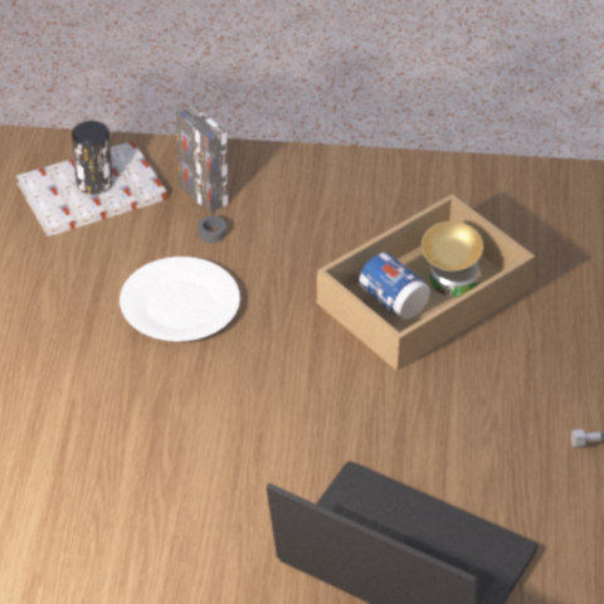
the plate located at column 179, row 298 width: 0.2 metres
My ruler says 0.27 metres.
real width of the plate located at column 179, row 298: 0.27 metres
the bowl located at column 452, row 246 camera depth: 4.44 metres
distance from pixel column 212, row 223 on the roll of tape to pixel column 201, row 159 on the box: 0.16 metres
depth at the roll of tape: 4.6 metres
